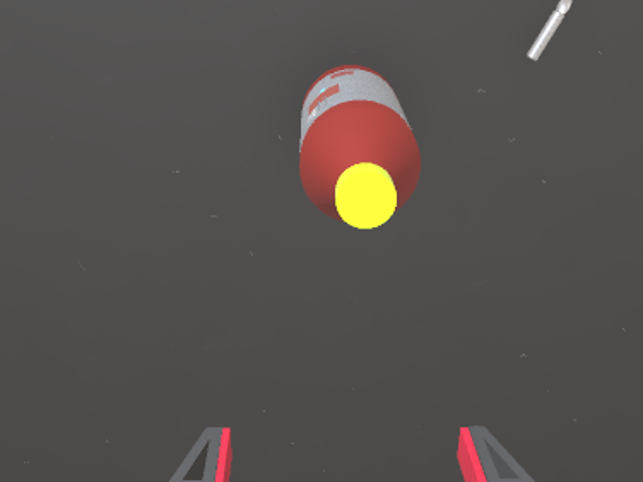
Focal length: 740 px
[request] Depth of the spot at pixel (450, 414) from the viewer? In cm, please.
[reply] 63
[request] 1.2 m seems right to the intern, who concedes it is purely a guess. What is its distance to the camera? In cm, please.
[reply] 63
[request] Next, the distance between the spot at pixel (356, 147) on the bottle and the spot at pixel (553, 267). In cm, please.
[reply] 25.6
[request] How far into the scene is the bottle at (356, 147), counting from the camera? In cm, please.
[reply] 38.7
